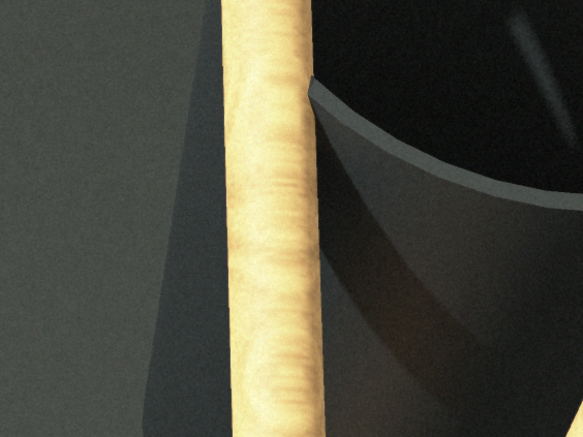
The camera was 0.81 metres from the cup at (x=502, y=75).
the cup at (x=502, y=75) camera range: 0.81 metres
